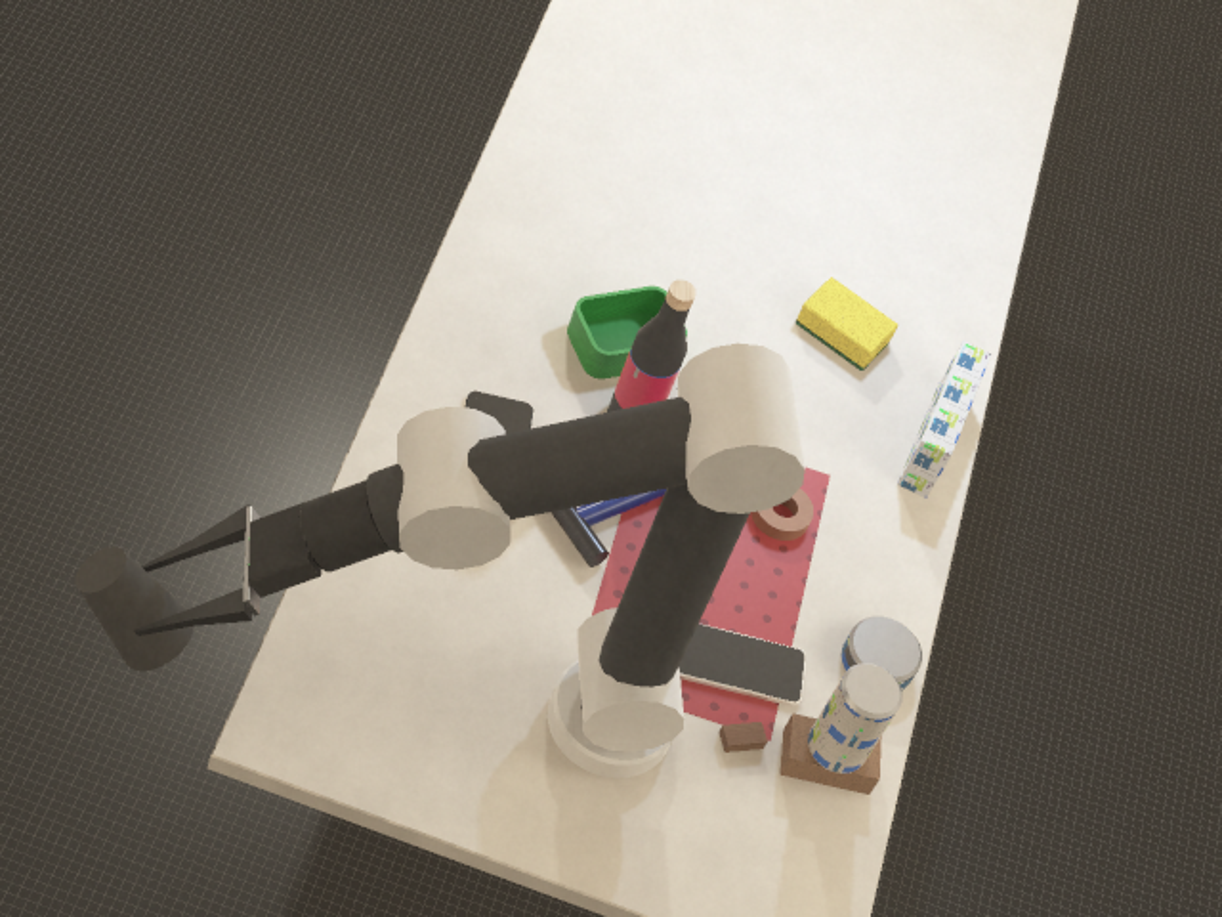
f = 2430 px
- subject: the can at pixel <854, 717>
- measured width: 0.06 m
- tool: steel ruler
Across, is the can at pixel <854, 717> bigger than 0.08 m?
Nope

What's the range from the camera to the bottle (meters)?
Depth: 2.52 m.

